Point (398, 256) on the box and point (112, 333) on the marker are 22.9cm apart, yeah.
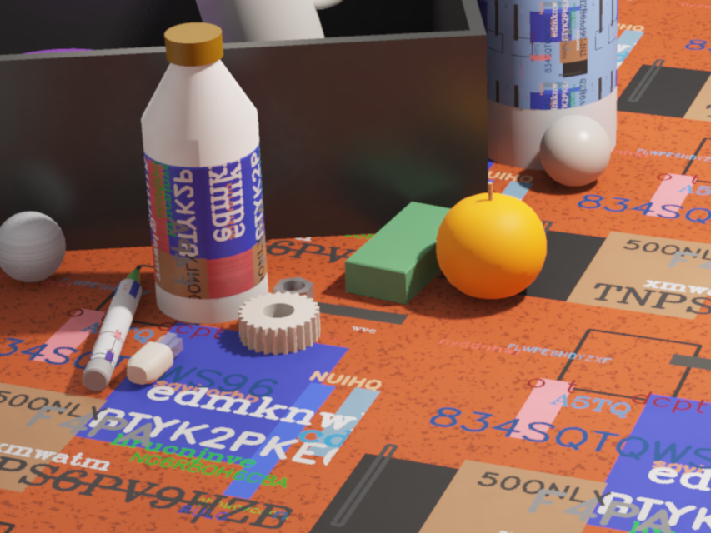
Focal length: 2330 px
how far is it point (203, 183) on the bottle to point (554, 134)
approximately 35.5cm

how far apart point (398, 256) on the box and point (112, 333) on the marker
22.9cm

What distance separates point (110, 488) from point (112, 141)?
approximately 37.6cm

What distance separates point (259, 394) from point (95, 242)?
approximately 28.1cm

